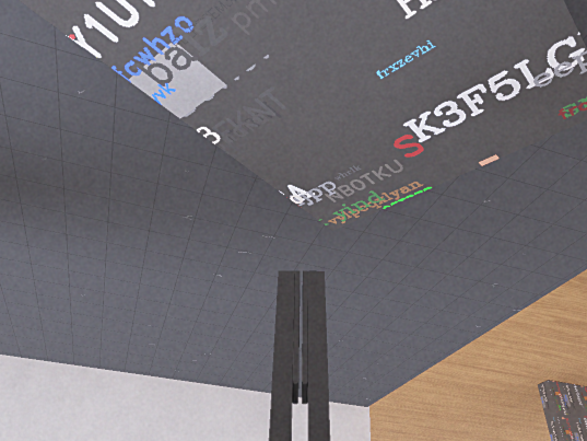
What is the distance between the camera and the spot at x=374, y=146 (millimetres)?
about 206 millimetres

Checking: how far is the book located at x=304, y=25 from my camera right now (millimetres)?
about 162 millimetres

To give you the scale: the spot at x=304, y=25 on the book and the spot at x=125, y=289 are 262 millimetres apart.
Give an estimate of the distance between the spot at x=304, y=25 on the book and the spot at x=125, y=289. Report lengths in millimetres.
262 millimetres

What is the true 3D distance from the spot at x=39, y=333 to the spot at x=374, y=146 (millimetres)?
about 363 millimetres

